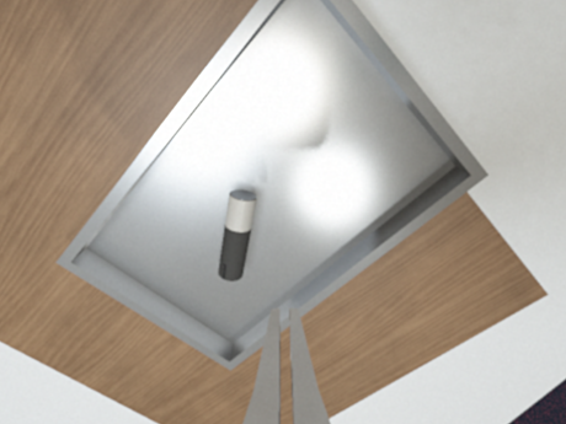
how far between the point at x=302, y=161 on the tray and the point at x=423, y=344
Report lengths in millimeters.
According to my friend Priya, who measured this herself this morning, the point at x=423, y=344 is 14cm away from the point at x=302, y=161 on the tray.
140 mm.

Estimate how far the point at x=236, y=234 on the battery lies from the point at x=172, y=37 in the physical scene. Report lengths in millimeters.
~82 mm.

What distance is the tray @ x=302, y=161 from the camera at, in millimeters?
~141 mm.

